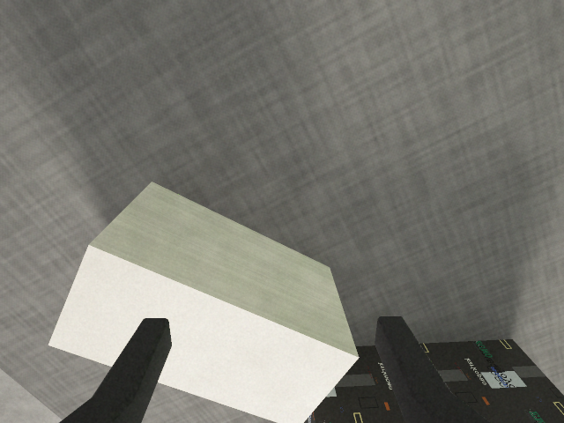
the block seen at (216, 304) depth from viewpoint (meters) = 0.134
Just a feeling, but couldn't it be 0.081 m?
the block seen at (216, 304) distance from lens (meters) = 0.134
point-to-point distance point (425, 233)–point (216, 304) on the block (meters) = 0.141
